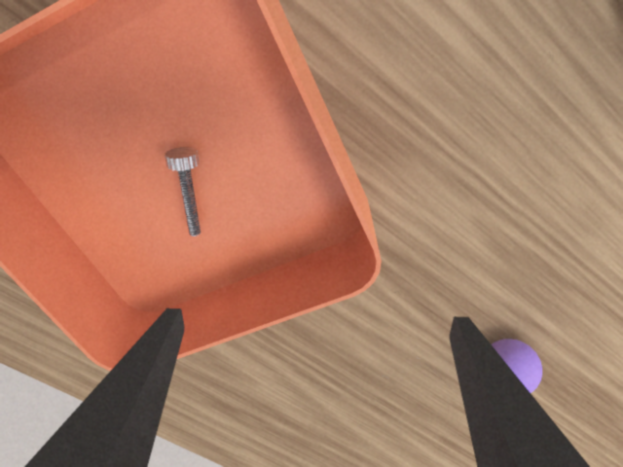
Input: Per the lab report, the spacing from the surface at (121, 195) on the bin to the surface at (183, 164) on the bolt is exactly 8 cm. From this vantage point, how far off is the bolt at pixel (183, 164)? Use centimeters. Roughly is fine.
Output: 38 cm.
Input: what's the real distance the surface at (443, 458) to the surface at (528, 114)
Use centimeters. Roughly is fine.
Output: 45 cm.
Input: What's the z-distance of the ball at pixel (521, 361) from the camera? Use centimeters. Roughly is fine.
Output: 48 cm.
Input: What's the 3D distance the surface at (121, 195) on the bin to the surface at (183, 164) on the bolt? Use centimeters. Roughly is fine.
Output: 8 cm.
